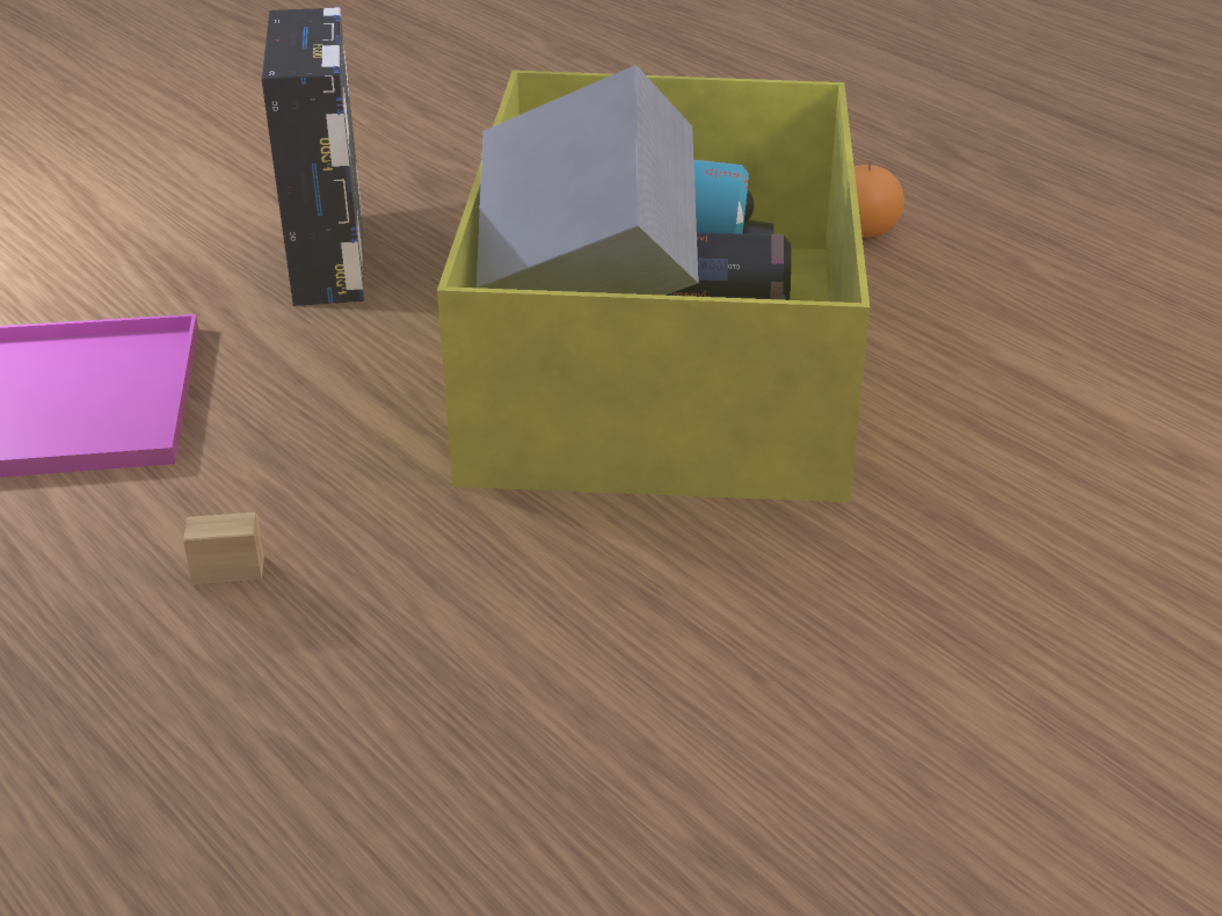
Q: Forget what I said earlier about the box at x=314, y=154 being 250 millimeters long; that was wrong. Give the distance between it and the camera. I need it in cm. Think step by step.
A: Physical size ≈ 25.9 cm
Endpoints: (297, 10), (328, 303)
Size in the image = √((328 - 297)² + (303 - 10)²) = 295 px
Focal length ≈ 1570 px
Distance from the camera = focal length × physical size / size in the image = 1570 × 25.9 / 295 = 137.8 cm
